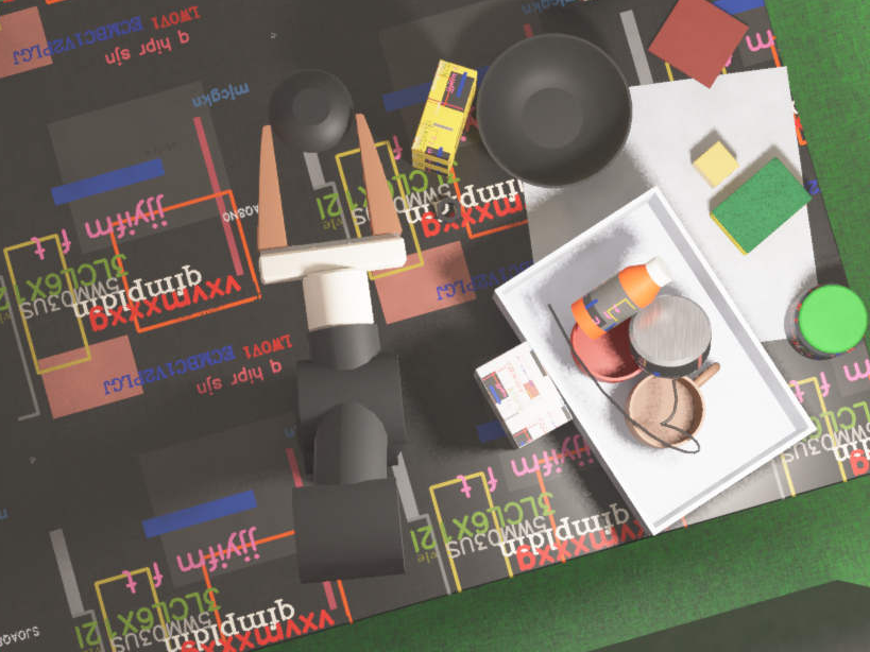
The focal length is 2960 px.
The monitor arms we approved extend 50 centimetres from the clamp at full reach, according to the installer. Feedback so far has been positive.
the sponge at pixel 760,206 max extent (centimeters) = 9
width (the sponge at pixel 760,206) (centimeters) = 6
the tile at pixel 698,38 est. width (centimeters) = 8
